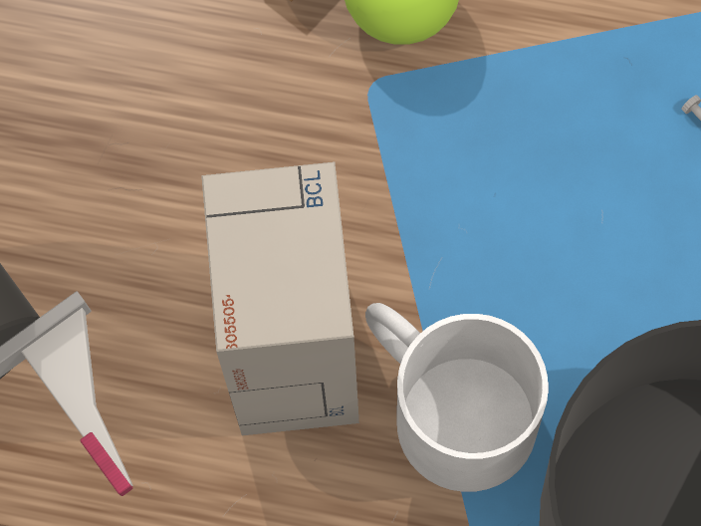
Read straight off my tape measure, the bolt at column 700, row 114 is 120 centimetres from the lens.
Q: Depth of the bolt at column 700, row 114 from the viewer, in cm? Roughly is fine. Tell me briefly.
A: It's 120 centimetres away.
